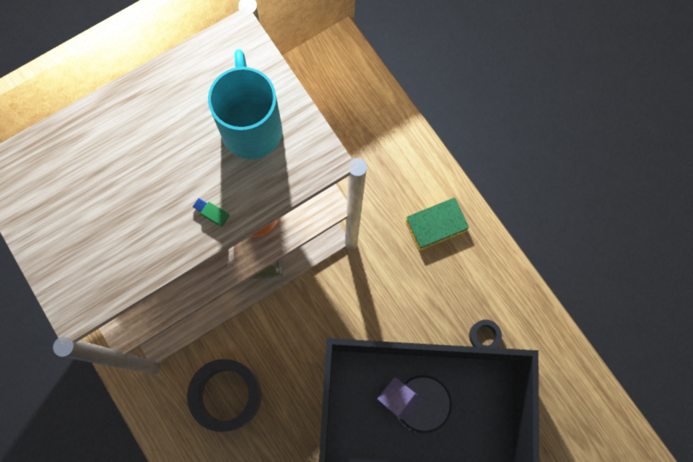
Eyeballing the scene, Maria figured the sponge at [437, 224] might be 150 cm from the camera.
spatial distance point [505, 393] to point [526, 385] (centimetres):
8.4
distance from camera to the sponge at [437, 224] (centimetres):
115.9
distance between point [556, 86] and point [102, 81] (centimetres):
142.7
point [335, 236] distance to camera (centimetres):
116.5
